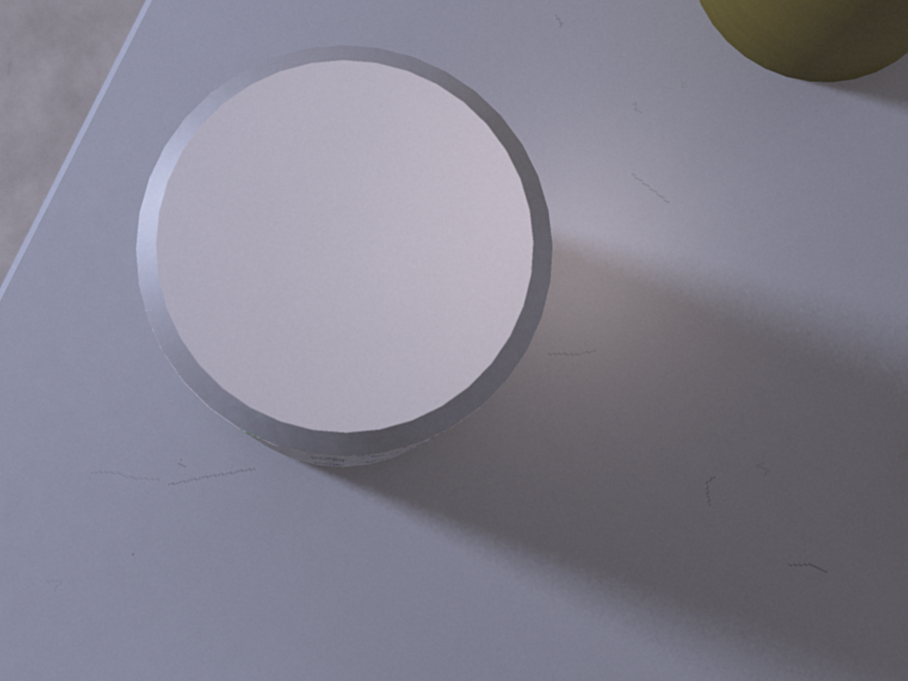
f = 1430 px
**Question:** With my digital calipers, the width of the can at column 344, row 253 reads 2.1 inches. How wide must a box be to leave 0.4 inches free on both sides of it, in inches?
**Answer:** 2.9 inches

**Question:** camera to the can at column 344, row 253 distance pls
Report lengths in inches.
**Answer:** About 7.2 inches

